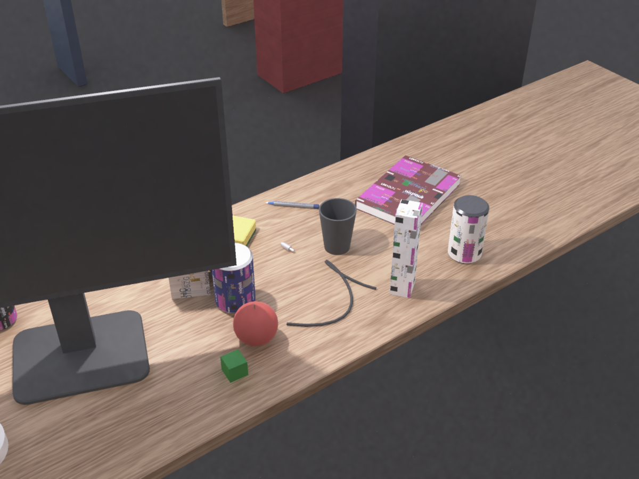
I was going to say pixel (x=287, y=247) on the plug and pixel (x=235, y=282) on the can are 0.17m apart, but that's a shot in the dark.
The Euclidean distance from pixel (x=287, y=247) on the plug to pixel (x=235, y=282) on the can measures 0.21m.
